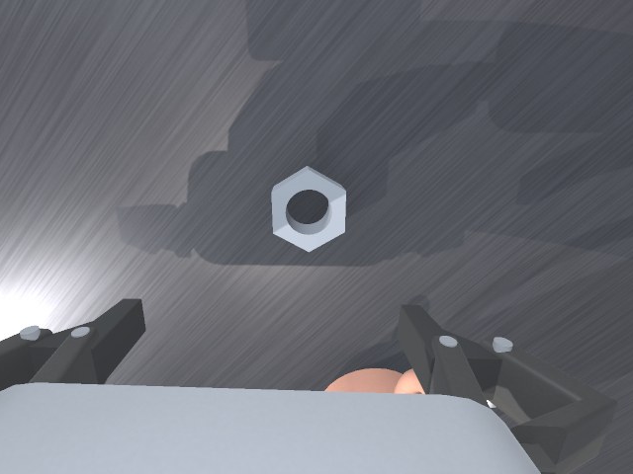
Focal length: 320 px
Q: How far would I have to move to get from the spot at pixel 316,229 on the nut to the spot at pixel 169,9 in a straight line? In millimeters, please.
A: 111 mm
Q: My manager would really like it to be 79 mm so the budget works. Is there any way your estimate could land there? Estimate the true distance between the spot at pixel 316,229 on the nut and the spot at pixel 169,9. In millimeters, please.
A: 111 mm
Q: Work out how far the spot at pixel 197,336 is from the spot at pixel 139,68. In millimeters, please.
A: 137 mm
